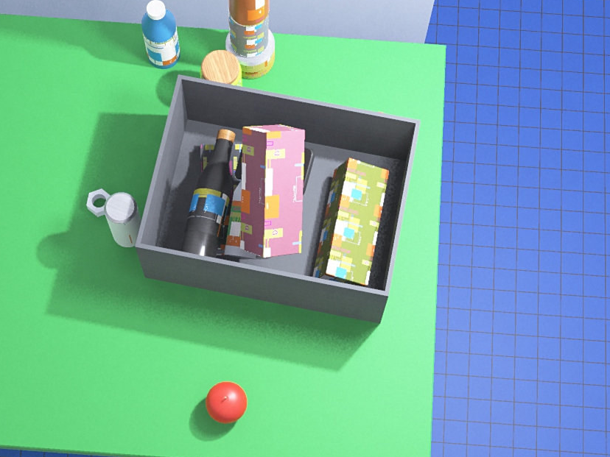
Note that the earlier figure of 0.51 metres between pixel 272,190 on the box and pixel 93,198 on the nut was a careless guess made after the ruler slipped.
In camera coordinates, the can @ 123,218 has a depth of 2.14 metres.
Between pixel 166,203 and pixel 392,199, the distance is 0.38 metres.
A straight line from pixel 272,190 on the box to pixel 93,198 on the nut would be 0.38 metres long.
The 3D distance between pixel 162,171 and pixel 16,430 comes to 0.48 metres.
